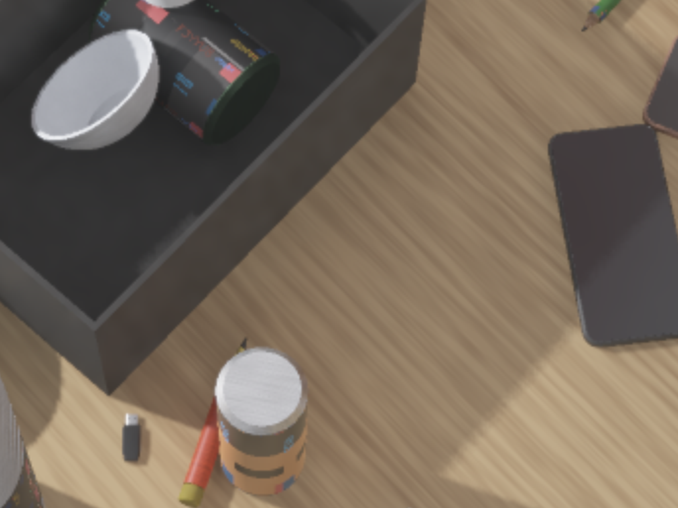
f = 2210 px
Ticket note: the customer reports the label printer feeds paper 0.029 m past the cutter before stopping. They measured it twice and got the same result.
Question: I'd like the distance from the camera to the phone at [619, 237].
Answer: 1.44 m

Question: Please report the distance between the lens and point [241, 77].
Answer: 1.4 m

